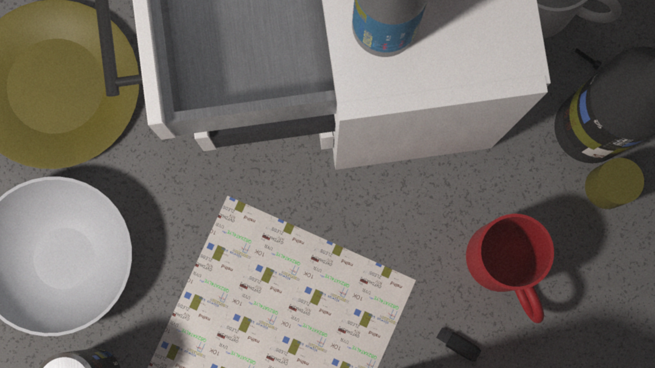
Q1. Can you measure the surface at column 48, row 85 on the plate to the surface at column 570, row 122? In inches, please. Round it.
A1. ~21 inches

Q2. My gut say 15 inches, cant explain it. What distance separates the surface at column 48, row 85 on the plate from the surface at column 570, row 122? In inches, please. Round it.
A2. ~21 inches

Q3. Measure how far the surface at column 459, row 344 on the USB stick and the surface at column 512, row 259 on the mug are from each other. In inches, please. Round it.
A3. ~4 inches

